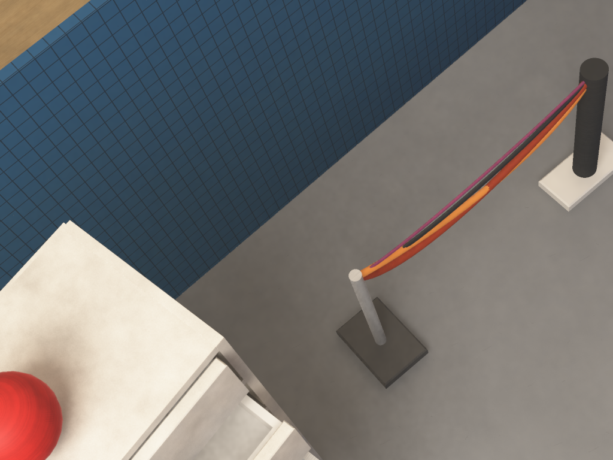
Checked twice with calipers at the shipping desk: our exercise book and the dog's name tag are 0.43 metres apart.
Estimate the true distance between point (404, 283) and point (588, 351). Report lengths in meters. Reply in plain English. The Euclidean distance from point (404, 283) to point (588, 351) measures 0.23 metres.
